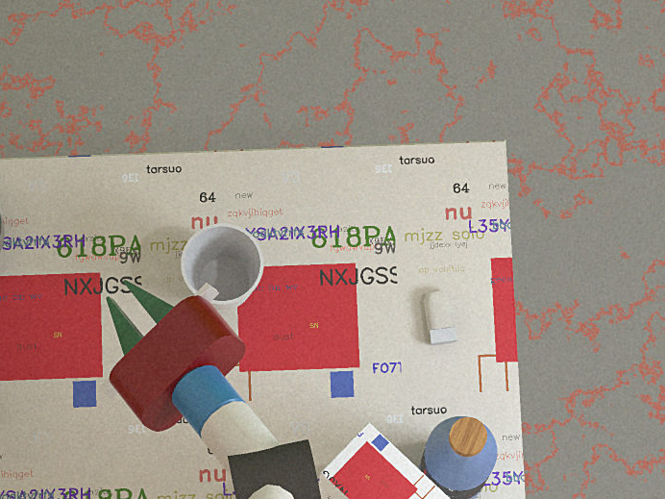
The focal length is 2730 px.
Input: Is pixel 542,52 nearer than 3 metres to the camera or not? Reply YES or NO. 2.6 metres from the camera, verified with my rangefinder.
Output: YES
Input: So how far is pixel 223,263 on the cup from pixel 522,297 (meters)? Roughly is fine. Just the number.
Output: 0.6
